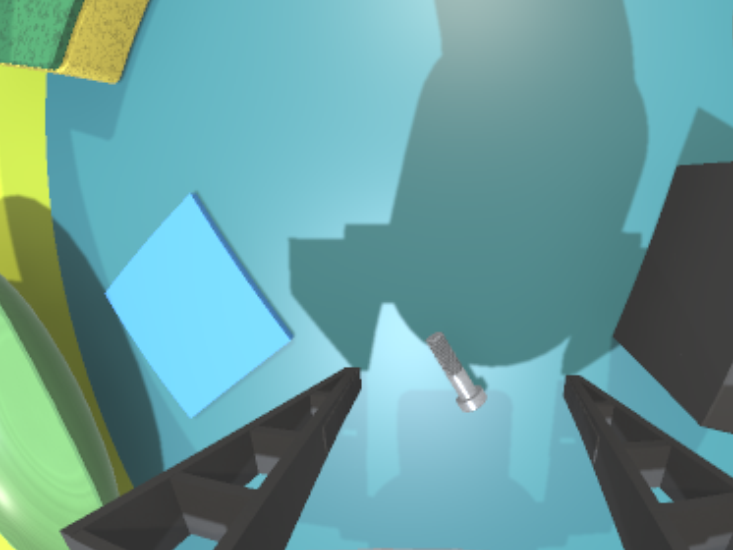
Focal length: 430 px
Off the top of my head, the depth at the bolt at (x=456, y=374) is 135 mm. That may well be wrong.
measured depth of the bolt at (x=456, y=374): 126 mm
